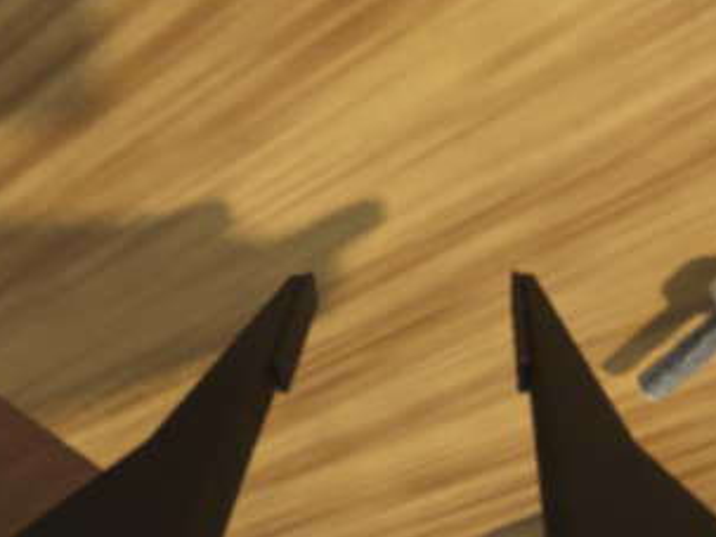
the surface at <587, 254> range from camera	13.8 cm
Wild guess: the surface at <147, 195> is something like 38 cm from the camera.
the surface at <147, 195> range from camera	14.8 cm
